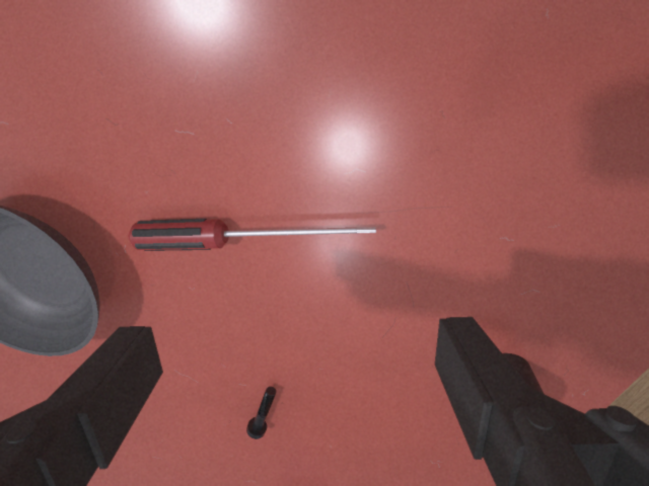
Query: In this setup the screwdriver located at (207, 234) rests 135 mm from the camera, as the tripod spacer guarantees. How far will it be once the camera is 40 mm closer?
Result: 95 mm.
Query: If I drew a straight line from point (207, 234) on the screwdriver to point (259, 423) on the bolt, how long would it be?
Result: Approximately 115 mm.
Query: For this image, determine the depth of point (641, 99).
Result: Approximately 107 mm.
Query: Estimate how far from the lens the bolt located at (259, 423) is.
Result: Approximately 190 mm.
